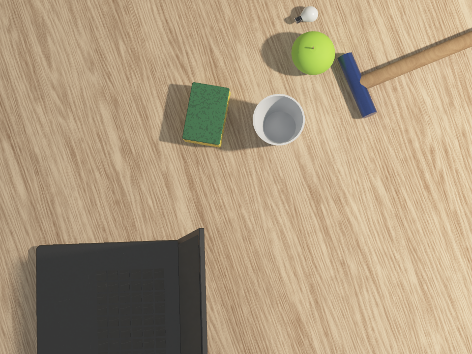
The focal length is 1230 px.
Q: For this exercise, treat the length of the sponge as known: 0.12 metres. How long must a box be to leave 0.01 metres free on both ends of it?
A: That comes to 0.14 metres.
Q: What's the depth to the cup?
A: 2.47 metres.
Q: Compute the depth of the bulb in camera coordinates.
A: That's 2.47 metres.
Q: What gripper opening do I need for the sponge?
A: 0.08 metres
